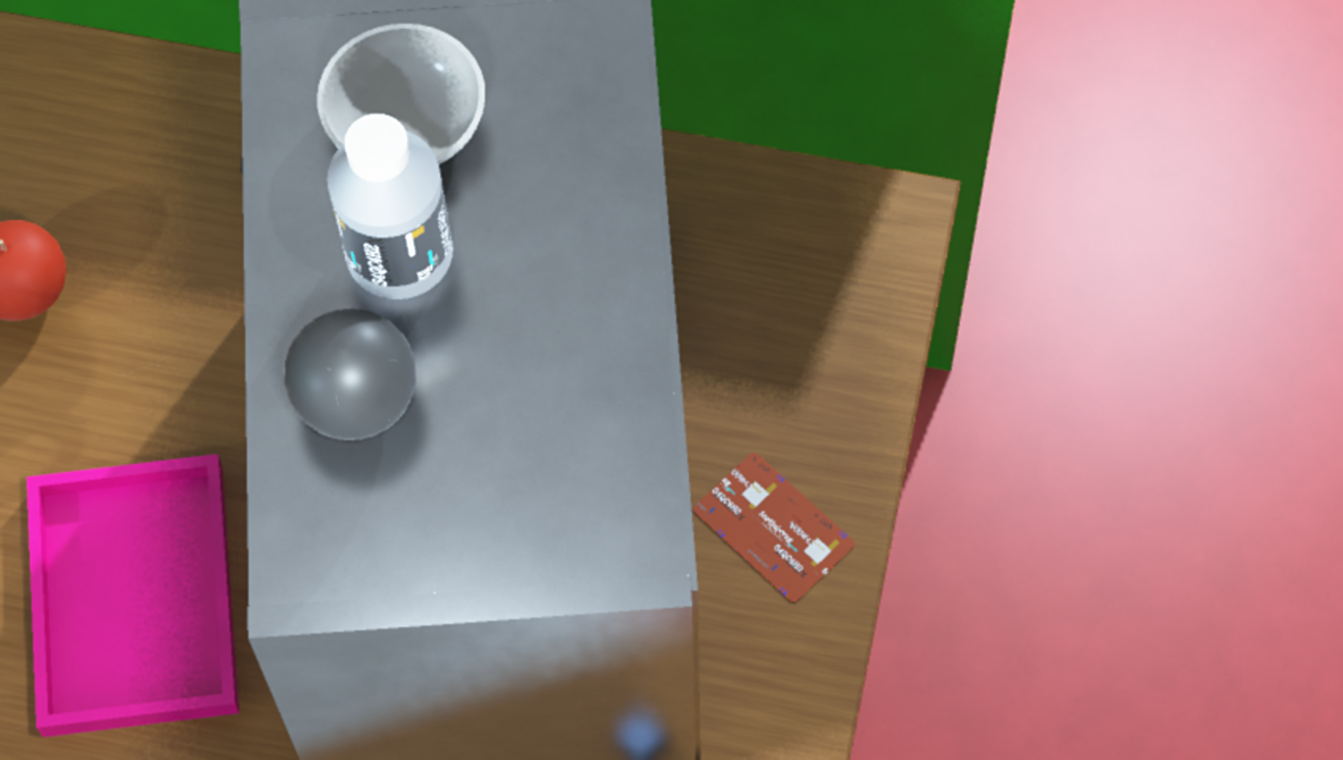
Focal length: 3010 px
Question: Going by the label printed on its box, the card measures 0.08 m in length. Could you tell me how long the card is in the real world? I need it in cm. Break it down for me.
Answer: Real size = 8.0 cm (given)
There's nothing to calculate: the length is 8.0 cm.
